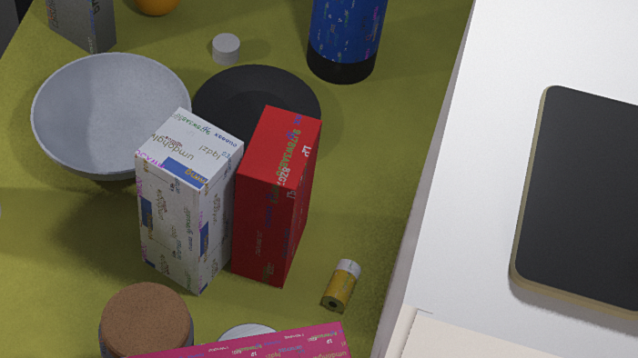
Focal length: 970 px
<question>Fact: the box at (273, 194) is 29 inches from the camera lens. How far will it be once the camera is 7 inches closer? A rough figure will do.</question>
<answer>22 inches.</answer>
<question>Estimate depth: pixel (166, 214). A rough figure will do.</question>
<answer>30 inches.</answer>
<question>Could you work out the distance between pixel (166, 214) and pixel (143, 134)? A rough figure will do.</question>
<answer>7 inches.</answer>
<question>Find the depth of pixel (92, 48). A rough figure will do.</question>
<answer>38 inches.</answer>
